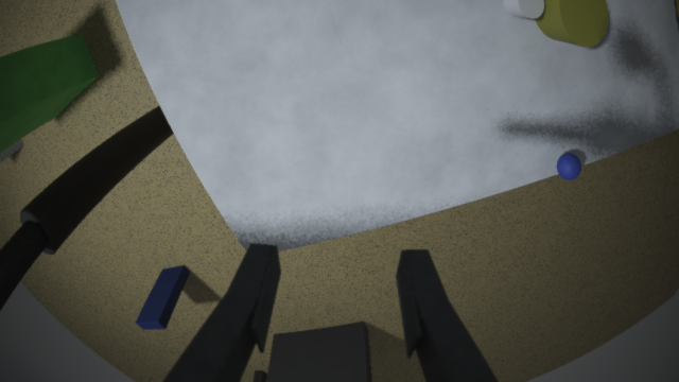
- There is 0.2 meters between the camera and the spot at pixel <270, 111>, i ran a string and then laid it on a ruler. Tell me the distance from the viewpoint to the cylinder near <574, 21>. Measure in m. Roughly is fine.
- 0.13 meters
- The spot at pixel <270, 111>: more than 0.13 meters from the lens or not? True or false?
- True
